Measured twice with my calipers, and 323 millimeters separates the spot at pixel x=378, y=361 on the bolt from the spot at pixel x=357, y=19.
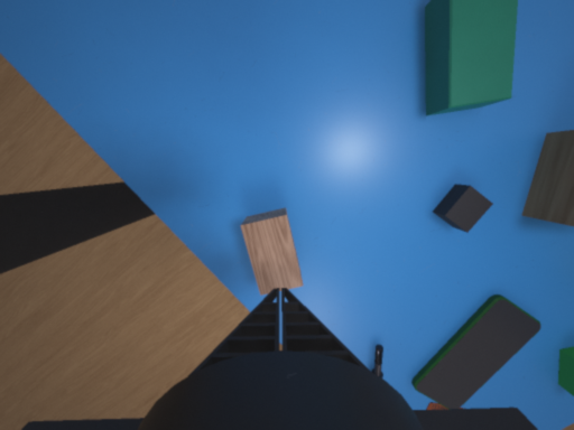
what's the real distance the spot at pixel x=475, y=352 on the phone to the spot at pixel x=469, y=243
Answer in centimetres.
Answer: 12.4cm
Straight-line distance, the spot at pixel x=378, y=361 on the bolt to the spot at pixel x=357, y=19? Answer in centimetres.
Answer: 32.3cm
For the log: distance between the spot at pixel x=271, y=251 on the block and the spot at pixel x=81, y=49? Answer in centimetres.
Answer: 22.4cm
